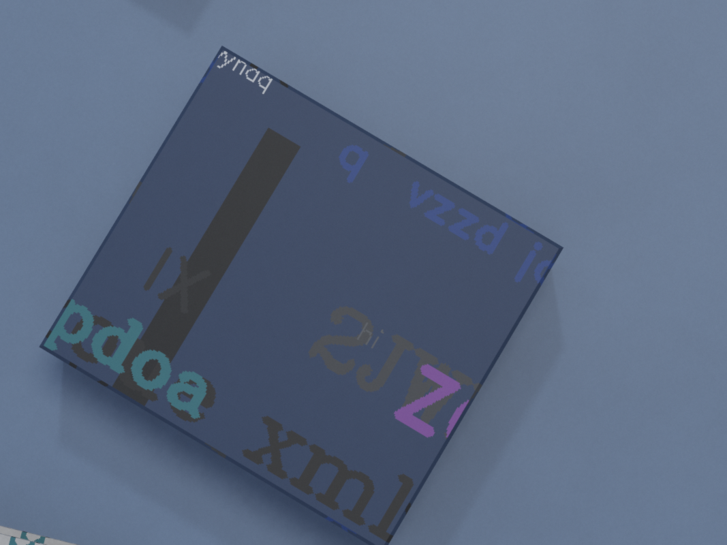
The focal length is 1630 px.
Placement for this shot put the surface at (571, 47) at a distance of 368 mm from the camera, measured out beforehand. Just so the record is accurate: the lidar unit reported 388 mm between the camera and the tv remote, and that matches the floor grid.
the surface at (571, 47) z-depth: 368 mm
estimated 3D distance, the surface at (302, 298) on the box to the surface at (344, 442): 31 mm
